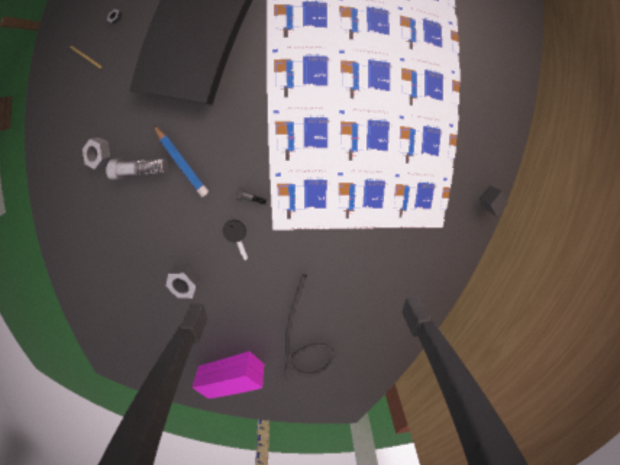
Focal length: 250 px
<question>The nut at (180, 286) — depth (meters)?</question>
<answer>0.289 metres</answer>
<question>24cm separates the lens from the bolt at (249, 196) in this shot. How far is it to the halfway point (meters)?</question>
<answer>0.12 metres</answer>
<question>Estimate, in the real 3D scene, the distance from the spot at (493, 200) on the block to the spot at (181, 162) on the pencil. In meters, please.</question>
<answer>0.353 metres</answer>
